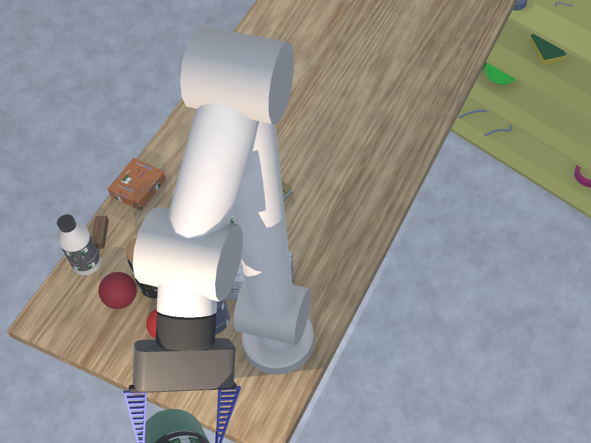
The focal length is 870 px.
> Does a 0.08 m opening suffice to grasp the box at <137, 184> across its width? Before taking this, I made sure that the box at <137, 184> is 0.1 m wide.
no
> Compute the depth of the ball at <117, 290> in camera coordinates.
1.88 m.
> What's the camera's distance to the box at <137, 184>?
The depth is 2.09 m.
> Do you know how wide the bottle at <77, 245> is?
0.07 m
